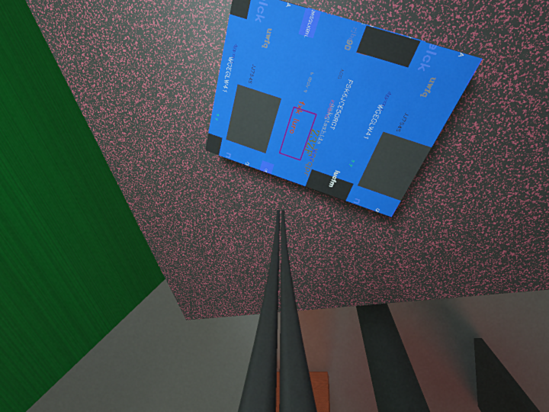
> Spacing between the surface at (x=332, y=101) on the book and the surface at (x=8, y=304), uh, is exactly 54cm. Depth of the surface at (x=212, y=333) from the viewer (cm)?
143.2cm
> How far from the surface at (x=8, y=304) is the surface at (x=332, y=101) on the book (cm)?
54cm
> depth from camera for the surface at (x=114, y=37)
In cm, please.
25.4cm
